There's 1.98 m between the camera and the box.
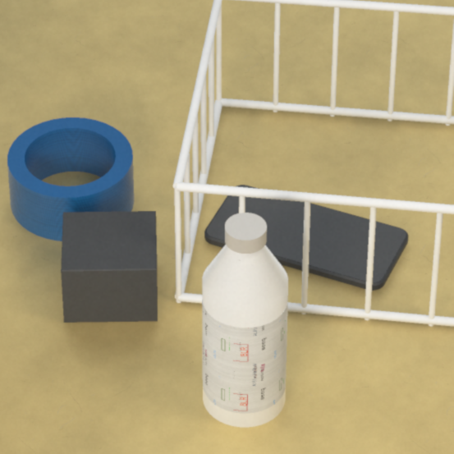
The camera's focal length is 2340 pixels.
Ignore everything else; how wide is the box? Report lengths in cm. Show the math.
Depth ≈ 198.0 cm (from the question)
Edges: (61, 267), (157, 266)
Size in pixels = sqrt((157 - 61)^2 + (267 - 266)^2) = 96 px
True size = depth * size in pixels / focal length = 198.0 * 96 / 2340 = 8.1 cm
